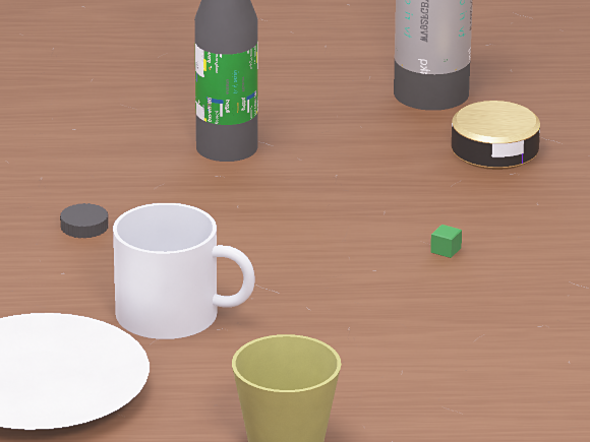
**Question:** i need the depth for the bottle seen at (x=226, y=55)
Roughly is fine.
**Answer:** 2.9 m.

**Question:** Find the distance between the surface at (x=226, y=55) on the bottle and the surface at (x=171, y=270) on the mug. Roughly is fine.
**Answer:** 0.3 m.

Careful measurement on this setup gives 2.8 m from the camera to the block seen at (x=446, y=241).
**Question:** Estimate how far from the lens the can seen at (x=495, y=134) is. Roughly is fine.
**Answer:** 2.9 m.

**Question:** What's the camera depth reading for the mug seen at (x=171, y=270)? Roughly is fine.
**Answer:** 2.6 m.

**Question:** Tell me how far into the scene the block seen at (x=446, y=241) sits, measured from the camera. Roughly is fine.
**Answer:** 2.8 m.

